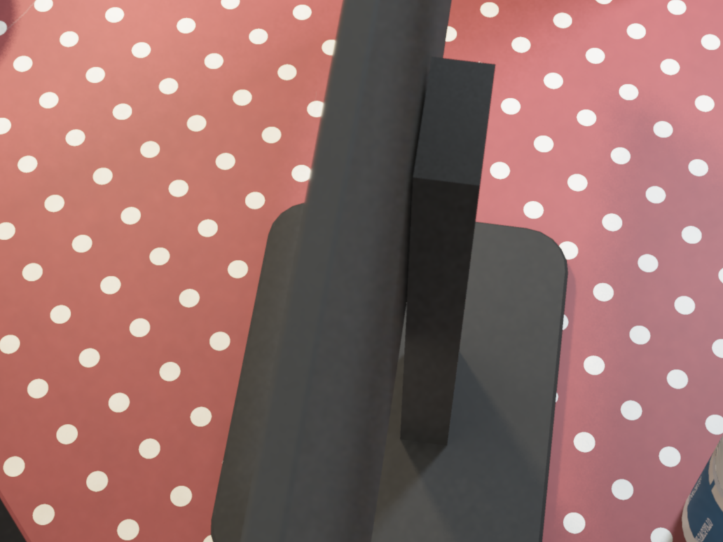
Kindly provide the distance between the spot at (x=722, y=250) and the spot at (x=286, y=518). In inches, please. Around 25 inches, point to point.
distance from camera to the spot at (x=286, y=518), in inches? Around 11.1 inches.
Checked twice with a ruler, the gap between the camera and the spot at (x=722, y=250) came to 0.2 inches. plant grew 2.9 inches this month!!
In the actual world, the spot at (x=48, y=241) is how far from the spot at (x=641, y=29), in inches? It comes to 15 inches.
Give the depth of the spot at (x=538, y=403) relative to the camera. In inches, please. That's 32.3 inches.
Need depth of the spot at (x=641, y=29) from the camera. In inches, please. Maybe 37.2 inches.
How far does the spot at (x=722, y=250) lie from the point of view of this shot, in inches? It looks closer to 34.4 inches, so I'd double-check that 0.2 inches.
